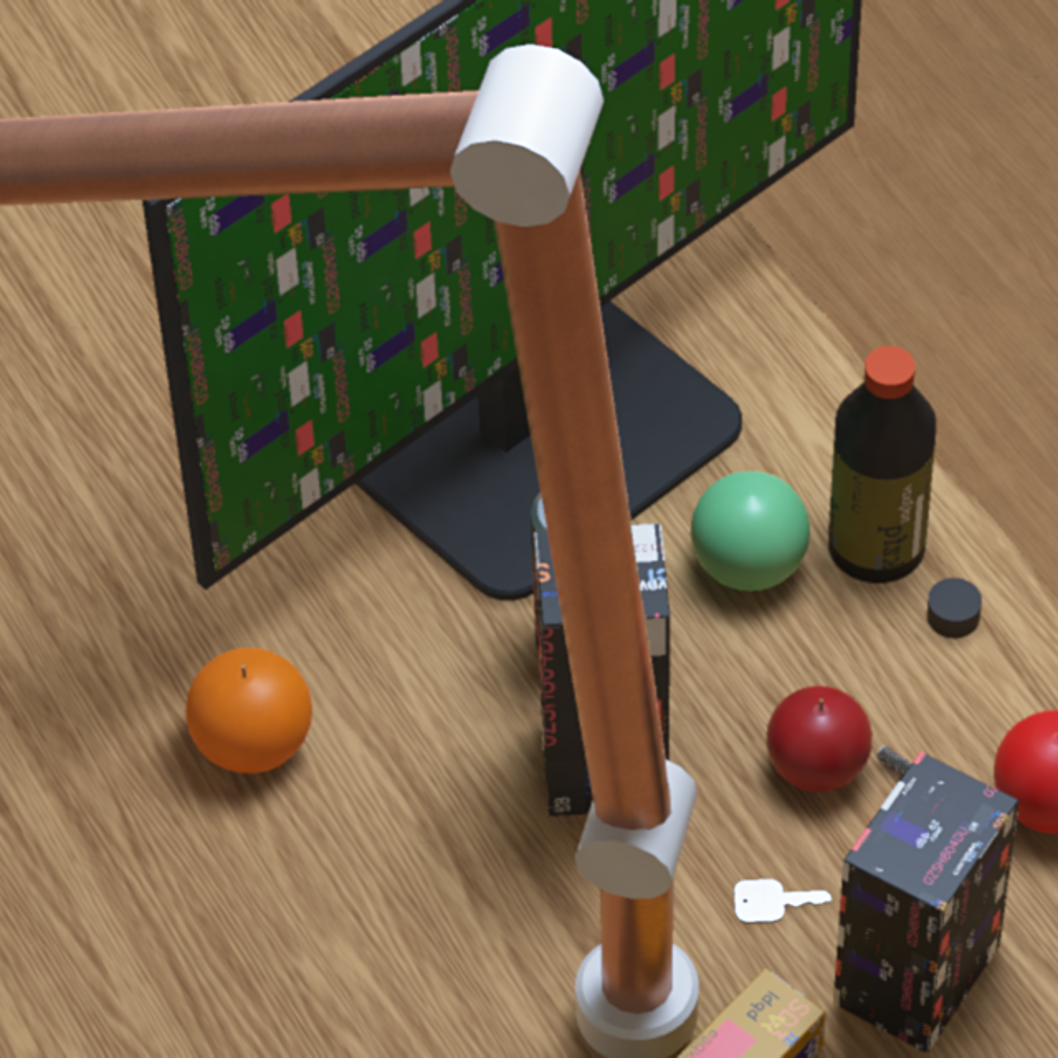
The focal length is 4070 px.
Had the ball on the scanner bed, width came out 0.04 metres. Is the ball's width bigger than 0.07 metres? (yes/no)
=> No
